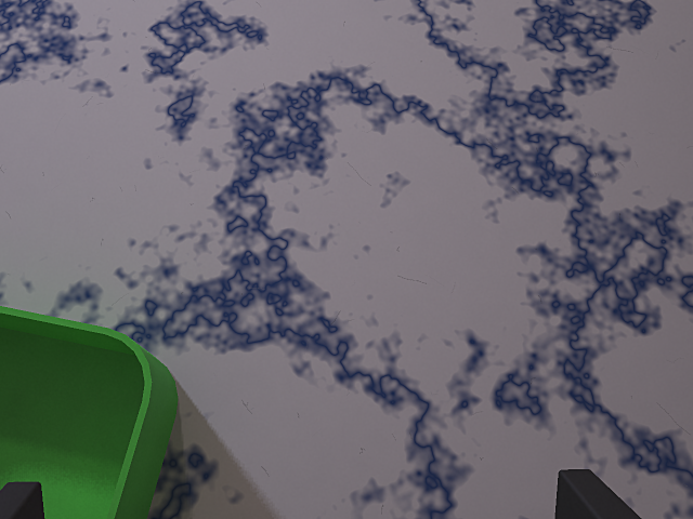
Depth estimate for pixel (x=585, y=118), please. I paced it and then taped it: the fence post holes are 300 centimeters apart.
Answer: 31.6 centimeters
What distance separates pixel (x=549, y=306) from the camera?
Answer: 27.9 centimeters
